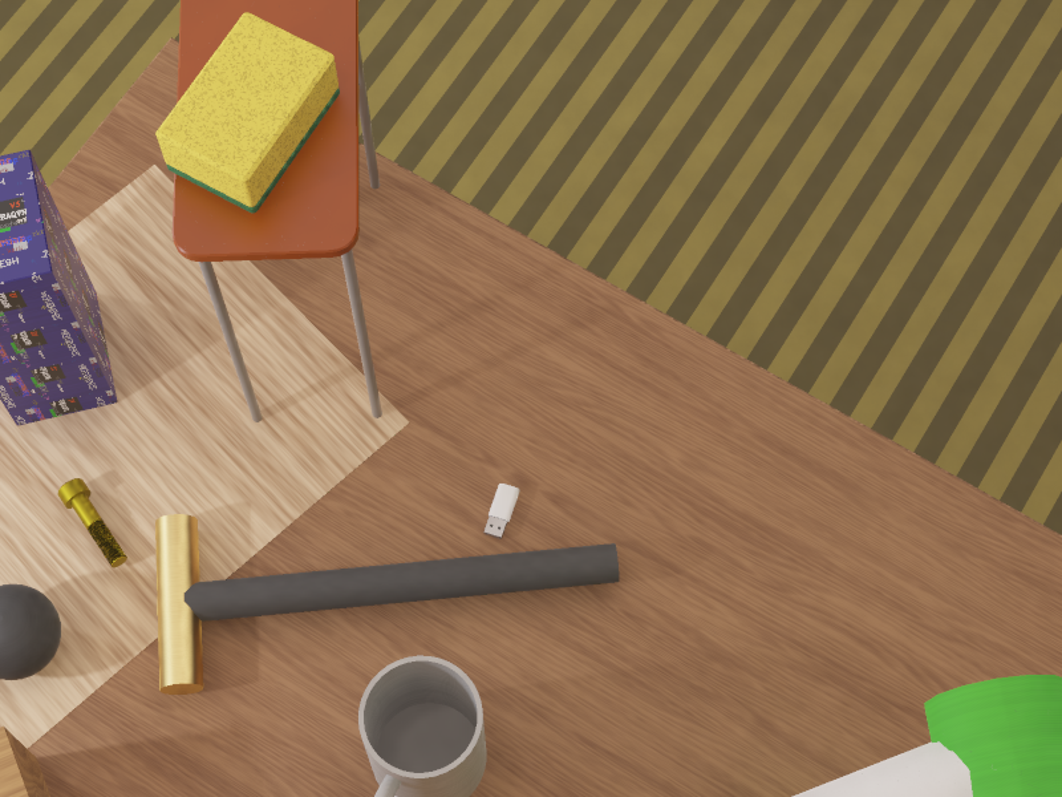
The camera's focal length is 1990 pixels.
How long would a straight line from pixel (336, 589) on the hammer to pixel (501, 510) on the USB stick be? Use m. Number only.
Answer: 0.119
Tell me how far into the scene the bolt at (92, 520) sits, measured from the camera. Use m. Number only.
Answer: 1.269
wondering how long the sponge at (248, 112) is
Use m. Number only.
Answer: 0.094
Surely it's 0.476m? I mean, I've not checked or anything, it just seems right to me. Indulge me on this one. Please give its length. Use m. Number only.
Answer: 0.094
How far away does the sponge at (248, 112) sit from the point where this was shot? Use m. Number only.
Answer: 1.038
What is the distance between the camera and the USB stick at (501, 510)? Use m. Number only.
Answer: 1.28
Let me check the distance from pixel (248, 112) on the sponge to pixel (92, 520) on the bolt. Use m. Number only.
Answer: 0.35
